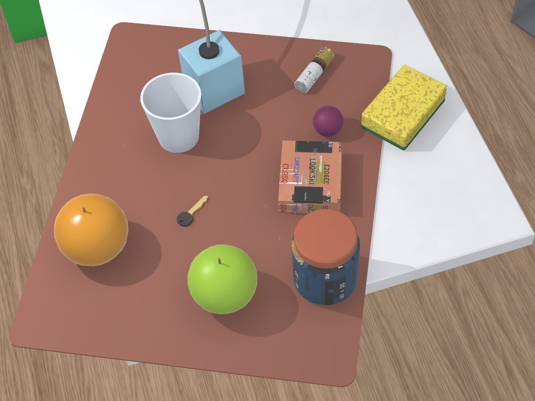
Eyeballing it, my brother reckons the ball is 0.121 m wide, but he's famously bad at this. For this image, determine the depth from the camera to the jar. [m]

~1.041 m

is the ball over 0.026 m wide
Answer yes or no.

yes

